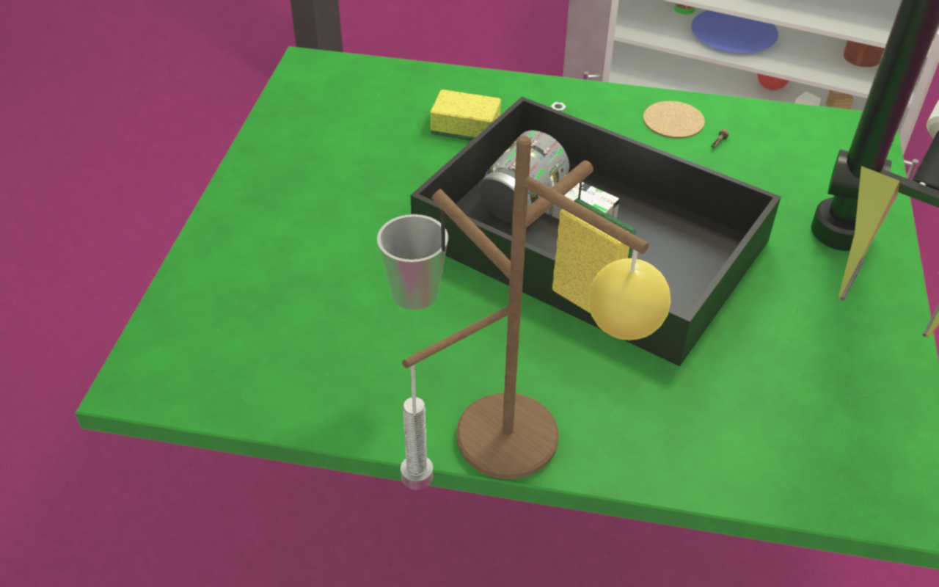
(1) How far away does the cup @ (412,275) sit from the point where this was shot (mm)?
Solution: The cup @ (412,275) sits about 1011 mm away.
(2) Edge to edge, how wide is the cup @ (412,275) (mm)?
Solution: Something like 62 mm.
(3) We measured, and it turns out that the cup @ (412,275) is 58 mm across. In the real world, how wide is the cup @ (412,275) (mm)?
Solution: The stated value is 58 mm.
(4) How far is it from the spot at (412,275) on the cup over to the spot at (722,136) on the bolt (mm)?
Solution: Straight line: 627 mm.
